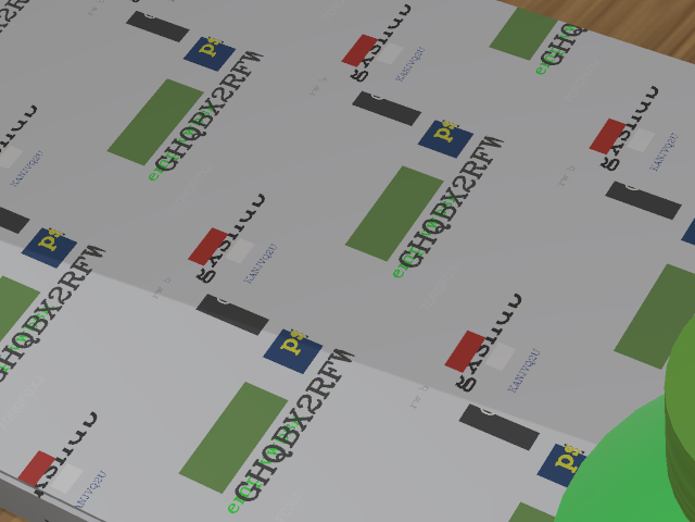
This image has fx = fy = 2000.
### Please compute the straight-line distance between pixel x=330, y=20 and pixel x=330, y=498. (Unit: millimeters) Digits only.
112

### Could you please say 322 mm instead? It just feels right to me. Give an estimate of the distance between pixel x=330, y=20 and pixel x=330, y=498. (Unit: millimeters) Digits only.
112

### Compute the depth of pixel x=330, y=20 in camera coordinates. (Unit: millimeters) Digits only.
402

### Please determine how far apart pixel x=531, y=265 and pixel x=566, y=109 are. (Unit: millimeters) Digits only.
38

